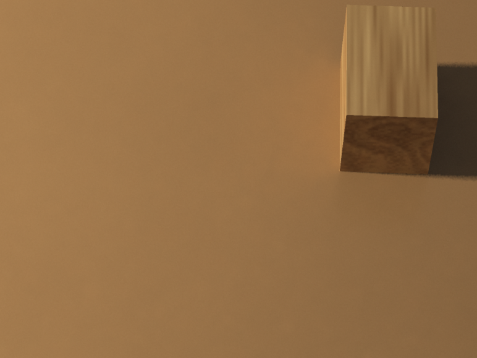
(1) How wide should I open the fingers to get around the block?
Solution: 0.032m or so.
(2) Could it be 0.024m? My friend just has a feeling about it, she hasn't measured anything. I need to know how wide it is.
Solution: My estimate is 0.032m.
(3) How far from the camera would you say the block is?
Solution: Roughly 0.774m from the viewpoint.
